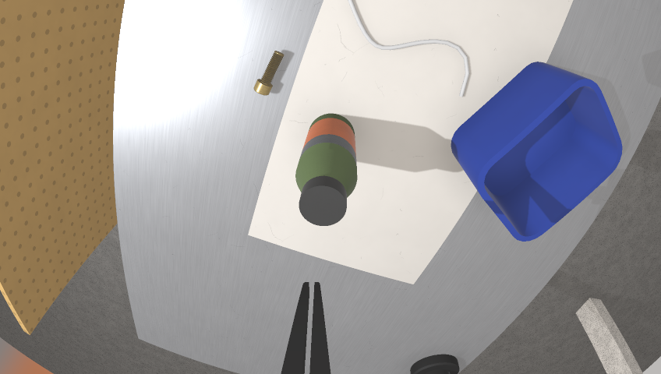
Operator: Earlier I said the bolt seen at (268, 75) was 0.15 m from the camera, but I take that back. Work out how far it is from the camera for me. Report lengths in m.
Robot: 0.277 m.
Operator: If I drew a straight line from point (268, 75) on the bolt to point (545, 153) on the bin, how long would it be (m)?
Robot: 0.3 m.
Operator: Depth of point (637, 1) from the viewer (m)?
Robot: 0.208 m.
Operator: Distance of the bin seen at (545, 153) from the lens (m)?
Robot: 0.306 m.
